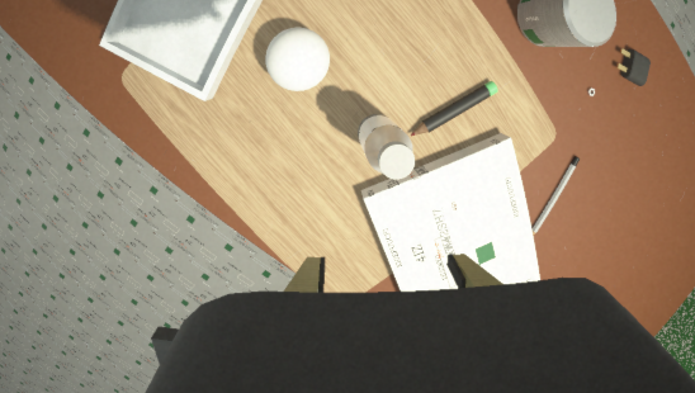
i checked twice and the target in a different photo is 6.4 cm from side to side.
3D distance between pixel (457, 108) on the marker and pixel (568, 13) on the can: 16.7 cm
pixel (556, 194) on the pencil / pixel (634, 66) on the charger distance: 21.3 cm
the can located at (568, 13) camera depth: 30.3 cm
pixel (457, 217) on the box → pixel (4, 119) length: 161.5 cm
